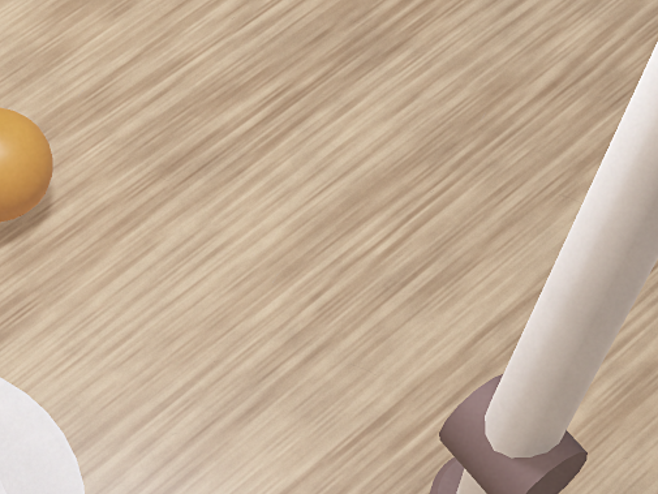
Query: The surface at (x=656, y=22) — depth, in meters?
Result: ~1.384 meters.
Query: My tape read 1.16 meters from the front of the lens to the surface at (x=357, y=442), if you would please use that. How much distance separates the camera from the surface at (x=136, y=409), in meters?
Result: ~1.159 meters.
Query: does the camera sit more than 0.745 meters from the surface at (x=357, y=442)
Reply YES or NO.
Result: YES.
